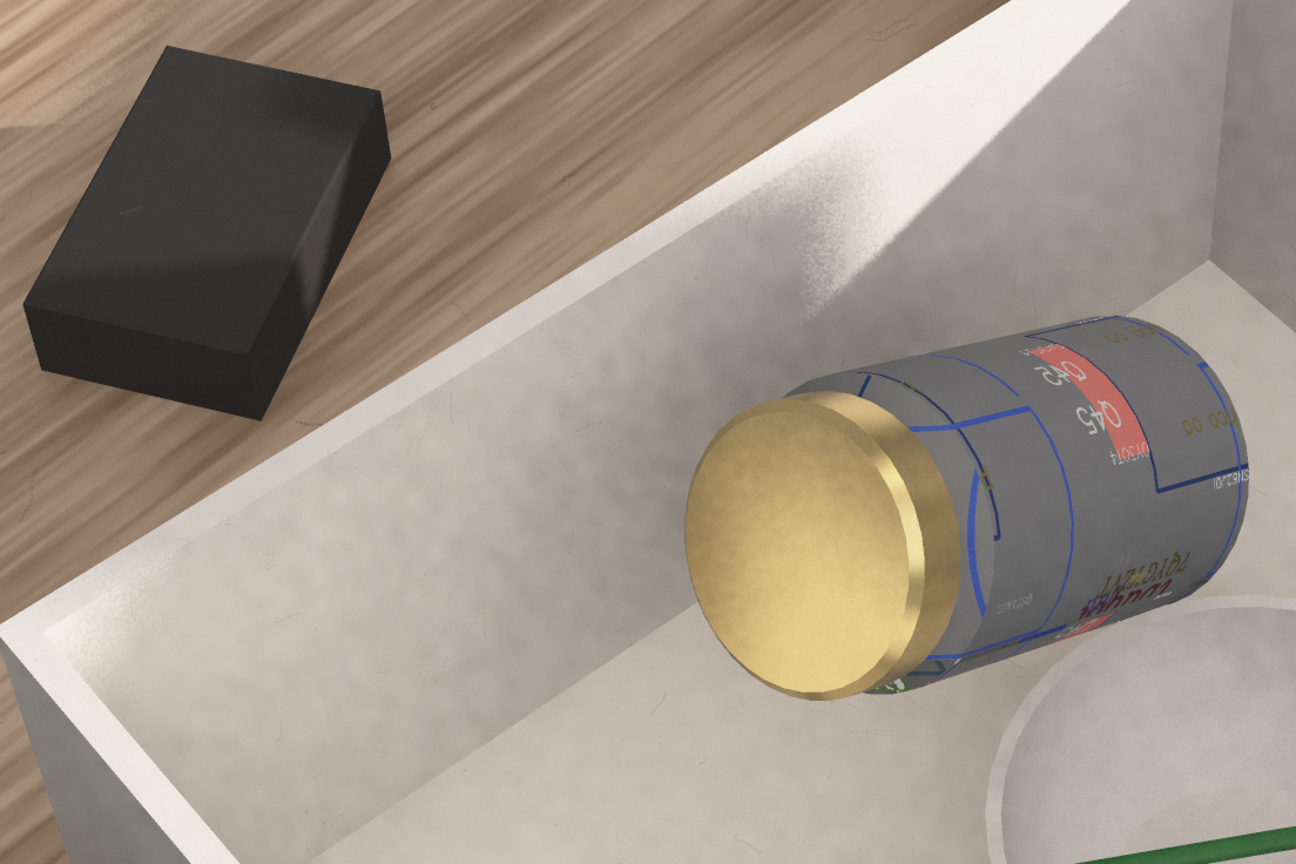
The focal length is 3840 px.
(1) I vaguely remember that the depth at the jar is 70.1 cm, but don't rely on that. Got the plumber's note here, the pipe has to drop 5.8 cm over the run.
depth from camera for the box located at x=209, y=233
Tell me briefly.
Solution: Estimated at 85.6 cm.
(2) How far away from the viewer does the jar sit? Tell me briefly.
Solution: Depth: 69.6 cm.
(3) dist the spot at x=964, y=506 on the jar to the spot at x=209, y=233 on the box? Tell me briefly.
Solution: I'd say 23.4 cm.
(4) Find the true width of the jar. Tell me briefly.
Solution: Around 5.9 cm, I'd say.
